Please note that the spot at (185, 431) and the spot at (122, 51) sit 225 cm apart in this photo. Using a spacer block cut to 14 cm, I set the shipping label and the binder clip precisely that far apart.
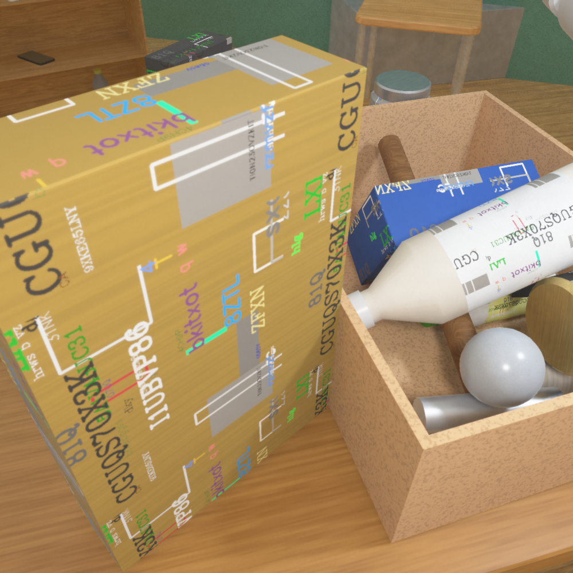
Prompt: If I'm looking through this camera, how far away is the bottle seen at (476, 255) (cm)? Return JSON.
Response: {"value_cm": 38}

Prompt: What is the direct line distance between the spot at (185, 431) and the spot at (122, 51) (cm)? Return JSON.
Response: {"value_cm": 225}

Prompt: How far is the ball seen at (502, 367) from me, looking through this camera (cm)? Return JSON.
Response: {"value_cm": 36}

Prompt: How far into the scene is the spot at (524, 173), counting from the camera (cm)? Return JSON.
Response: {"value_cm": 51}

